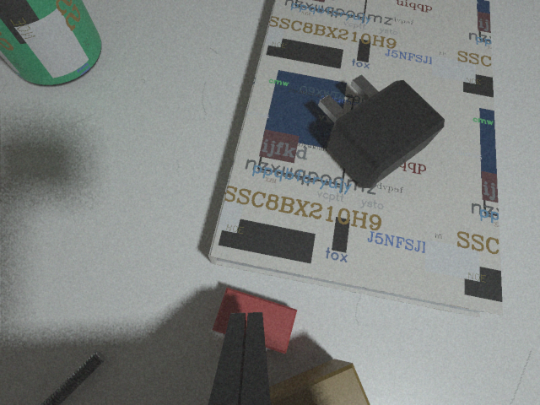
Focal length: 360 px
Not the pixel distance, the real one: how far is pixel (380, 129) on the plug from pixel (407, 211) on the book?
Roughly 4.3 cm
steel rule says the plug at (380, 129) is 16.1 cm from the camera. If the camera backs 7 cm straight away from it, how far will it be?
23.1 cm
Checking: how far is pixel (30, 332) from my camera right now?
Roughly 16.4 cm
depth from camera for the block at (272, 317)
Roughly 16 cm
